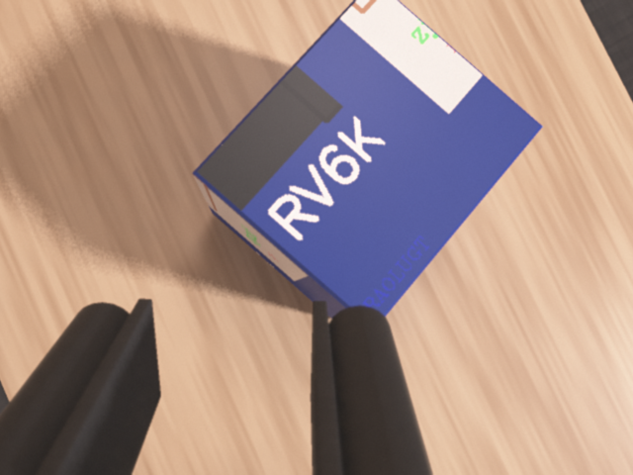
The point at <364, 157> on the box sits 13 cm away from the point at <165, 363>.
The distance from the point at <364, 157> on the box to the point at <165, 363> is 13 cm.
